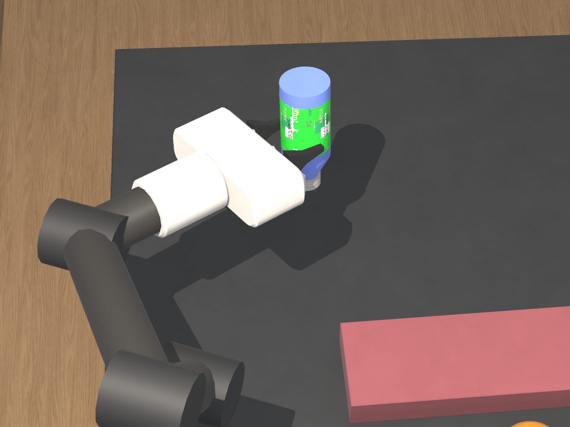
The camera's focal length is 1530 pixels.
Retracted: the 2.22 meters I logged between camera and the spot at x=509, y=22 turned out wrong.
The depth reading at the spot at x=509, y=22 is 2.96 meters.
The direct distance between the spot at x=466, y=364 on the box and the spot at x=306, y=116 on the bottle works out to 0.31 meters.
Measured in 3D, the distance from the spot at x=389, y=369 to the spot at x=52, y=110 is 1.4 meters.
